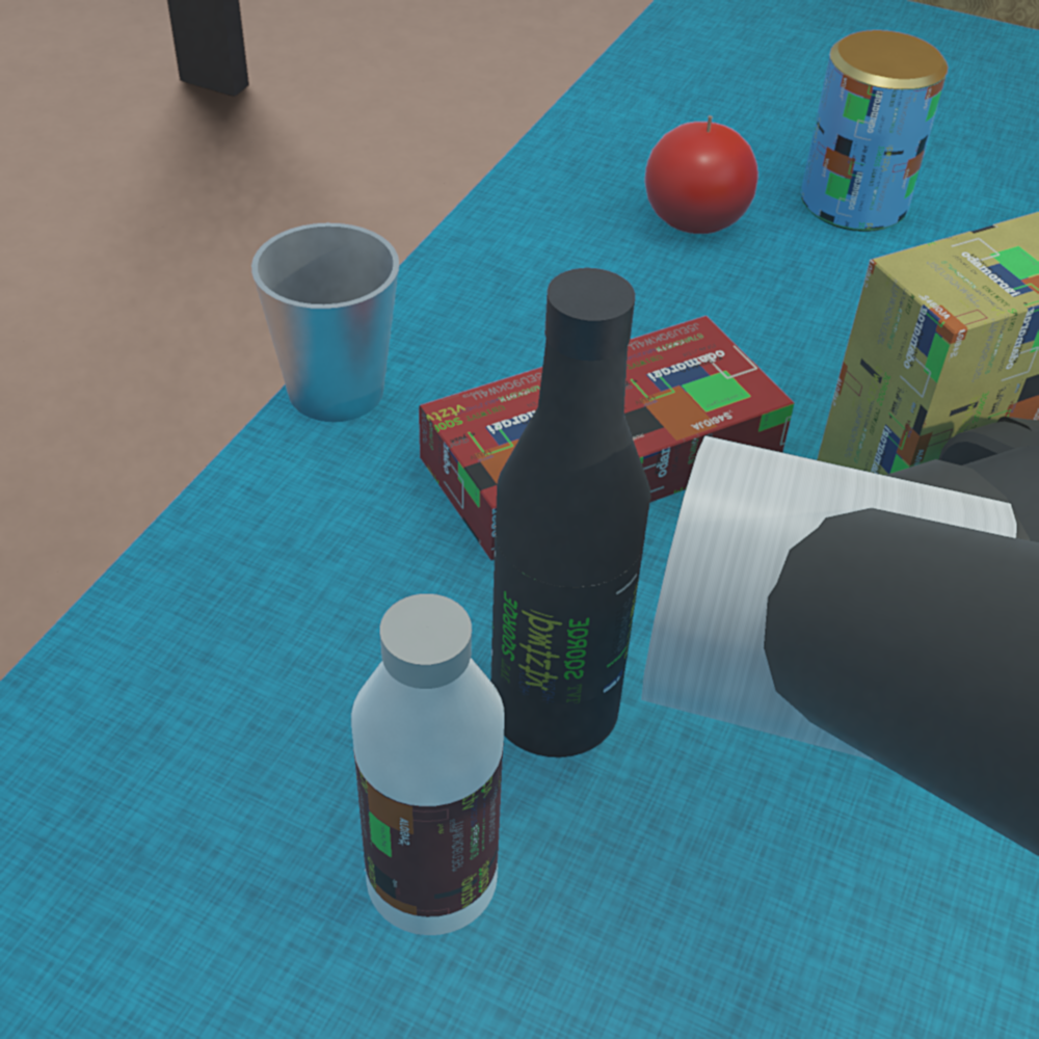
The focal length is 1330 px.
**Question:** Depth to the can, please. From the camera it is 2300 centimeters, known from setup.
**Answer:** It looks closer to 84.2 centimeters, so I'd double-check that 2300 centimeters.

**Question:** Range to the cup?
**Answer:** 69.3 centimeters

